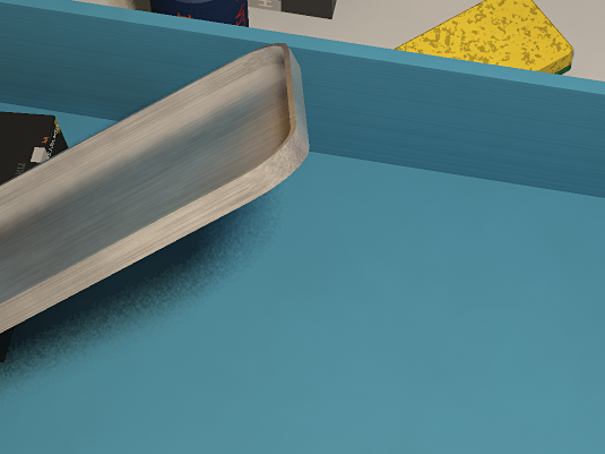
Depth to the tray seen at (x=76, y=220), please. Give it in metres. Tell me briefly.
The depth of the tray seen at (x=76, y=220) is 1.41 m.
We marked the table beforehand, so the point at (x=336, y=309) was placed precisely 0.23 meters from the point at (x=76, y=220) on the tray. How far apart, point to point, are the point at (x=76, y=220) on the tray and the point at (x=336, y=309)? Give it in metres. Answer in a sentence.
The direct distance between the point at (x=76, y=220) on the tray and the point at (x=336, y=309) works out to 0.23 m.
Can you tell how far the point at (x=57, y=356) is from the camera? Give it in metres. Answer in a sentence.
Measured from the camera, the point at (x=57, y=356) is 1.64 m away.
